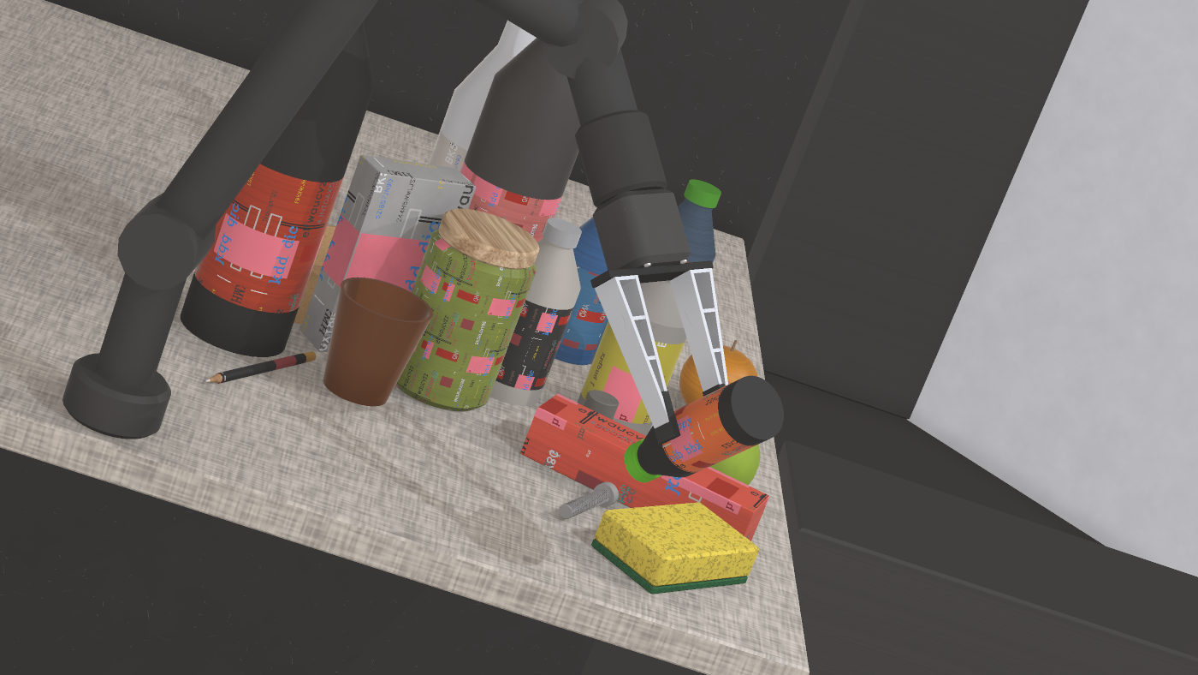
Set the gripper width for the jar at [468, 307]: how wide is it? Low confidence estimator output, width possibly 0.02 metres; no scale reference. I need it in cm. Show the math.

Depth ≈ 230.9 cm
Edge pixels: (411, 292), (514, 329)
Apparent size = √((514 − 411)² + (329 − 292)²) = 109 px
Focal length ≈ 2880 px
Real size = depth × apparent size / focal length = 230.9 × 109 / 2880 = 8.7 cm
